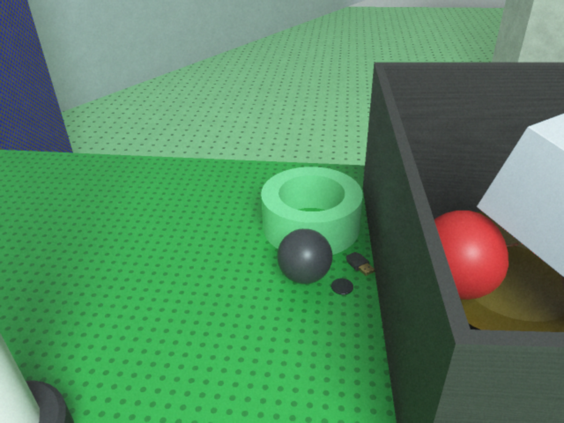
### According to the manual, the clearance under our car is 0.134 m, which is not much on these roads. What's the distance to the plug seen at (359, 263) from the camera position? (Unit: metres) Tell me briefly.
The depth is 0.523 m.

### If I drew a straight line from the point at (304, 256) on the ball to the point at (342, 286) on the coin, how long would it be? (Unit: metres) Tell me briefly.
Just about 0.06 m.

